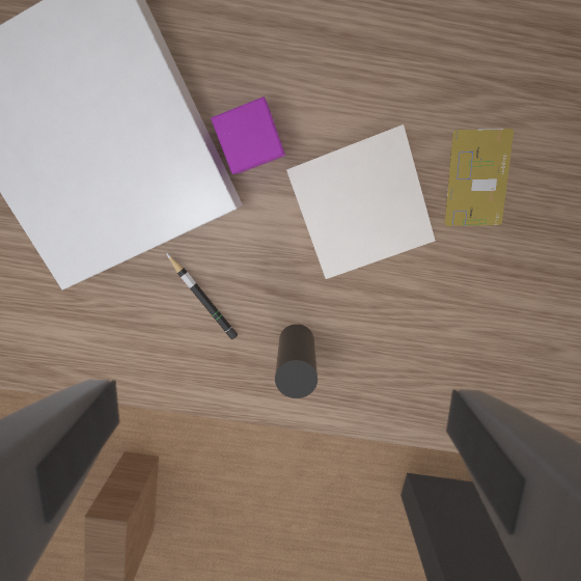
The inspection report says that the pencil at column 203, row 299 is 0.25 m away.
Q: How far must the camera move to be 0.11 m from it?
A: 0.14 m
